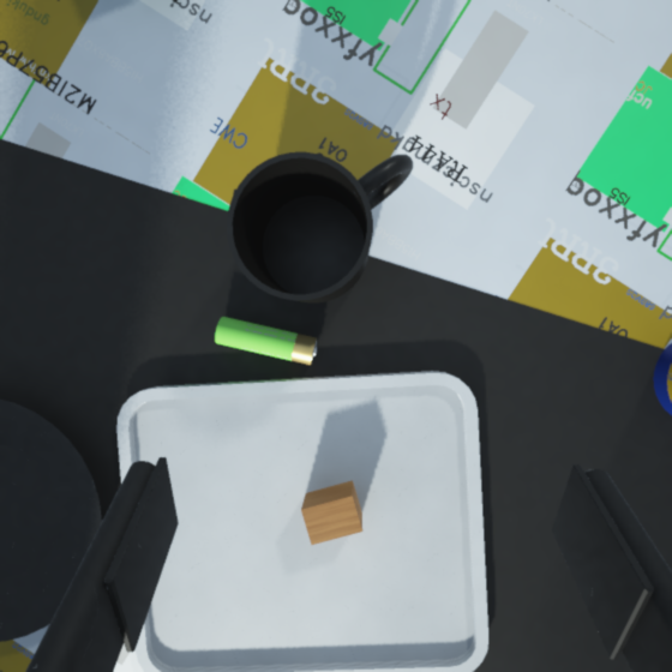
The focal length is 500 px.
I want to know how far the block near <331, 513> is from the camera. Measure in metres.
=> approximately 0.315 m
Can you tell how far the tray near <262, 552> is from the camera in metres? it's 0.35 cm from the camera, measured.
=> That 0.35 cm doesn't fit this picture. I'd estimate 0.348 m.
